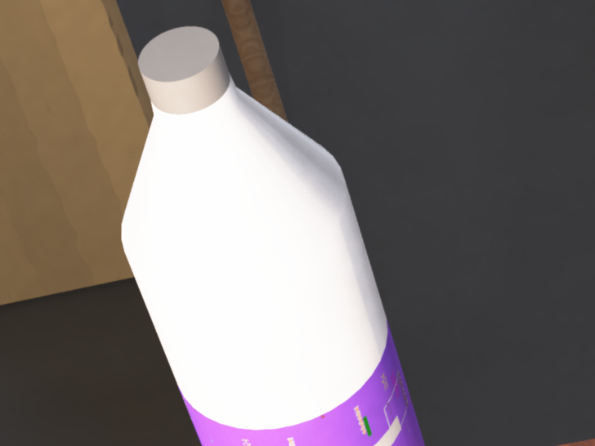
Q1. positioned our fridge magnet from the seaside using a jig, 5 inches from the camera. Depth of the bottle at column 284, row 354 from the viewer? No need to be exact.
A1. Approximately 35 inches

